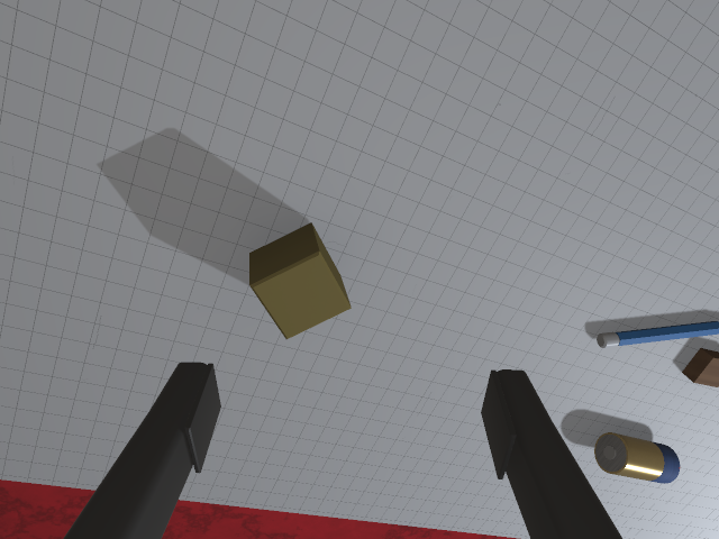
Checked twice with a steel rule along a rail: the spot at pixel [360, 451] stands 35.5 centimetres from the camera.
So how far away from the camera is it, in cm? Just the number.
35.5
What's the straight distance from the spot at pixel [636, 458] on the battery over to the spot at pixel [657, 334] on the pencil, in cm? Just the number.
10.5
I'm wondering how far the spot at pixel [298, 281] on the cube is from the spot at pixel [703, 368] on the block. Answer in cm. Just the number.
32.3
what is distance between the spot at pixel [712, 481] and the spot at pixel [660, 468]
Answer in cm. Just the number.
13.7
